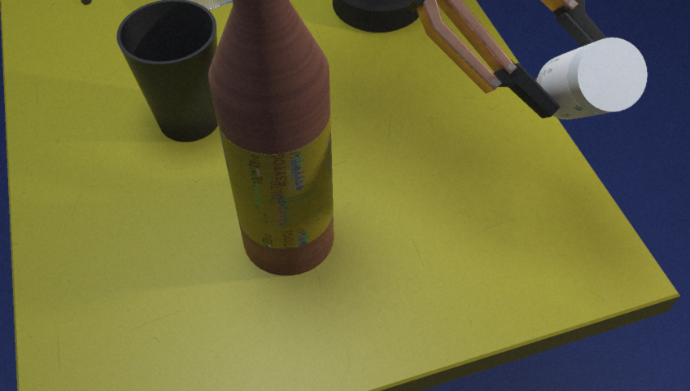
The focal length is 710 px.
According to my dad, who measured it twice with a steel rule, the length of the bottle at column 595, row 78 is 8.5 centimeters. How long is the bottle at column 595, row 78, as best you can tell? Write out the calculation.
Actual size = 8.5 cm (from the question)
Answer: 8.5 cm
